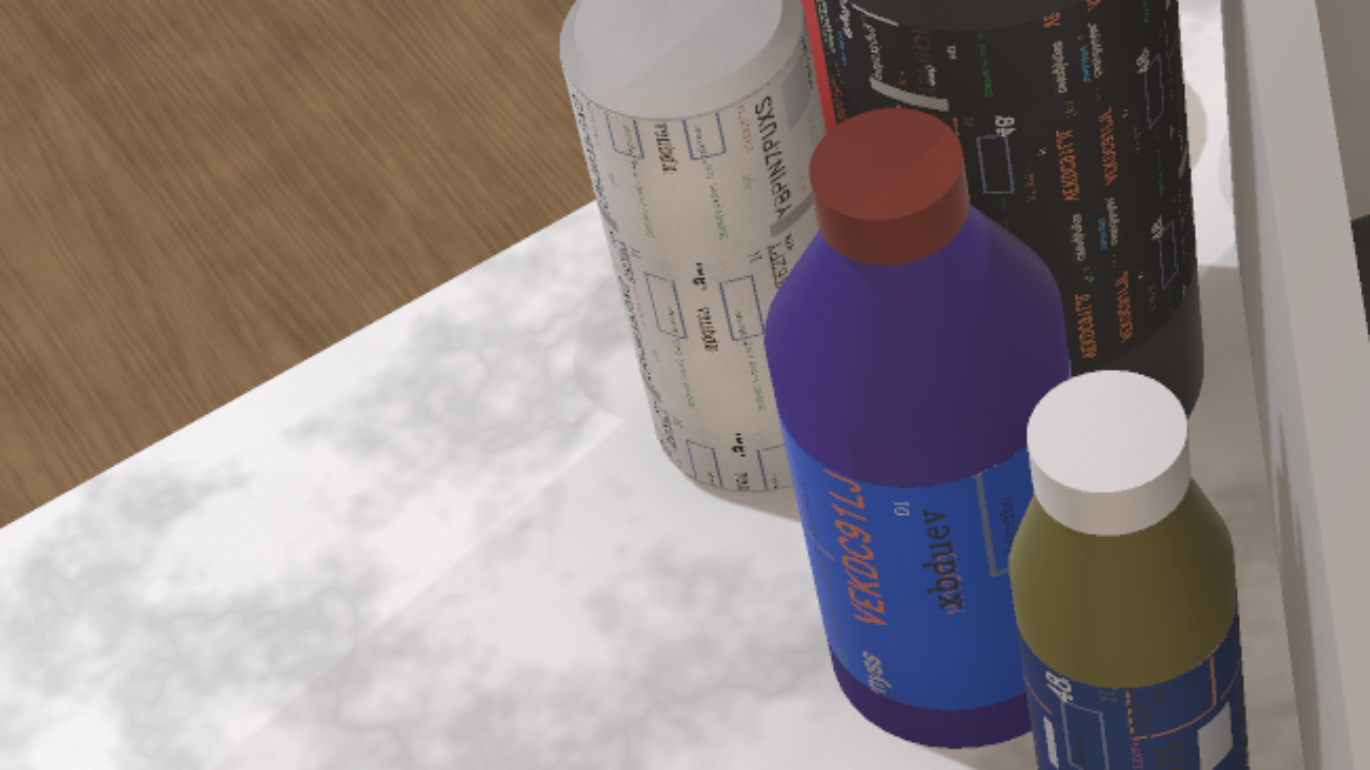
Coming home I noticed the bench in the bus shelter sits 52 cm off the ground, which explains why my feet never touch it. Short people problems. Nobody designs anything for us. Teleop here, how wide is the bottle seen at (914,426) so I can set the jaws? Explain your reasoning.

Distance ≈ 74.0 cm
Edge pixels: (788, 456), (1034, 407)
Size in pixels = √((1034 − 788)² + (456 − 407)²) = 251 px
Focal length ≈ 3630 px
Real size = distance × size in pixels ÷ focal length = 74.0 × 251 ÷ 3630 = 5.1 cm
